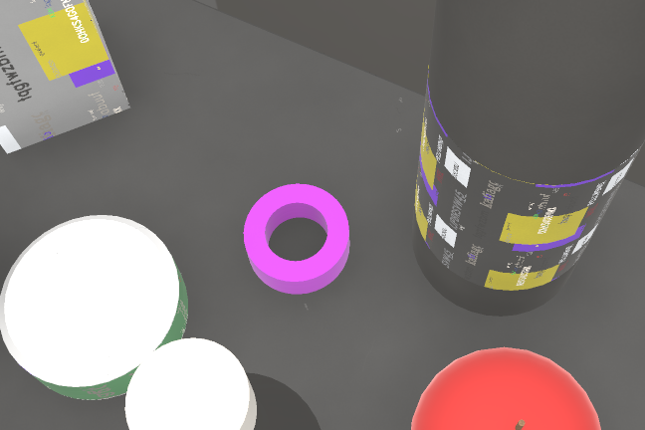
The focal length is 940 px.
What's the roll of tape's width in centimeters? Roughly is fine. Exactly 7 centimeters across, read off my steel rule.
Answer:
The roll of tape measures 7 centimeters across.
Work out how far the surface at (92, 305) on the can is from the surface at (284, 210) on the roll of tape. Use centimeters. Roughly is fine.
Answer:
In the real scene, the surface at (92, 305) on the can and the surface at (284, 210) on the roll of tape are separated by 14 centimeters, point to point.
